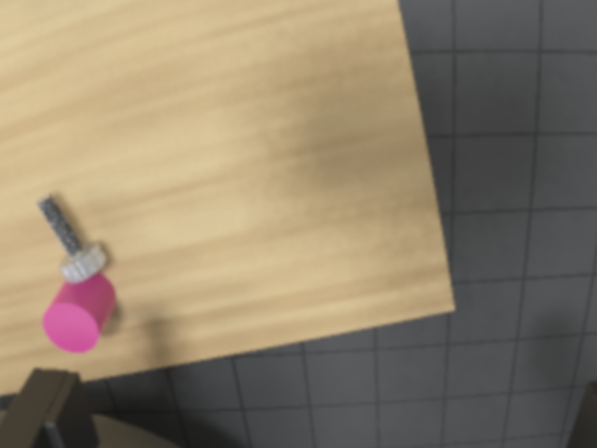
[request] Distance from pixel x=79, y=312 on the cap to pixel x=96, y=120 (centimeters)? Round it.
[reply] Around 5 centimetres.
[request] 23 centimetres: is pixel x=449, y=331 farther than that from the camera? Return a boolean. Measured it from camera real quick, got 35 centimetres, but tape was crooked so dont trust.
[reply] False.
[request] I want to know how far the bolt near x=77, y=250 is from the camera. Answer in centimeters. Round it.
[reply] Around 15 centimetres.
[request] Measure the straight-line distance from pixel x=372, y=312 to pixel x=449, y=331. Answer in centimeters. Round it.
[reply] Around 2 centimetres.
